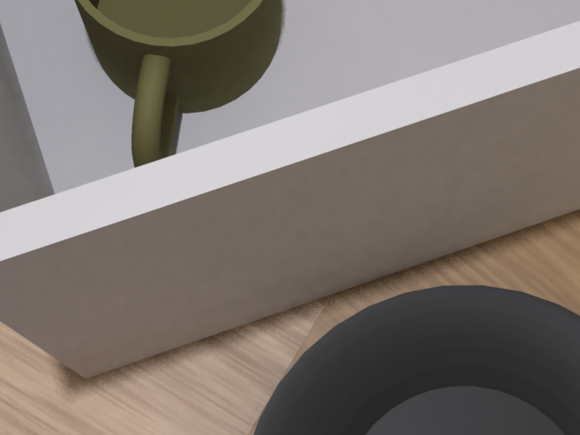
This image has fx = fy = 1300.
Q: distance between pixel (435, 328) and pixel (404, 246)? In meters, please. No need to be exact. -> It comes to 0.05 metres.
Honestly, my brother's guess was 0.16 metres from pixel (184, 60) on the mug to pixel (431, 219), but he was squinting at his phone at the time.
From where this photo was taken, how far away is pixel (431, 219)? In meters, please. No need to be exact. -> The camera is 0.41 metres from pixel (431, 219).
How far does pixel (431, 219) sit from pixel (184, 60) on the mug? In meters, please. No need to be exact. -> 0.11 metres
